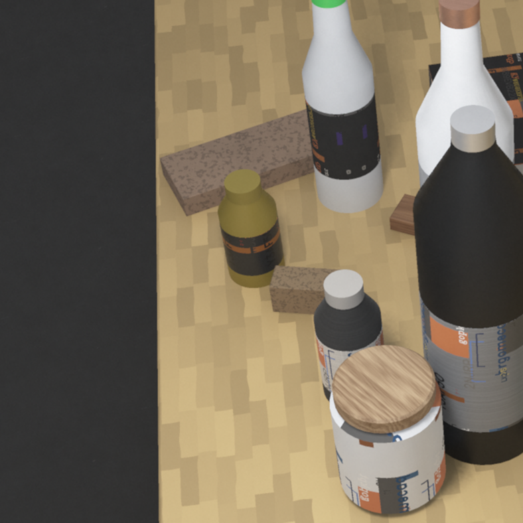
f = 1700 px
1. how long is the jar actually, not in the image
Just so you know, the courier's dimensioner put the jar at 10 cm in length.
10 cm
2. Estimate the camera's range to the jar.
about 94.3 cm
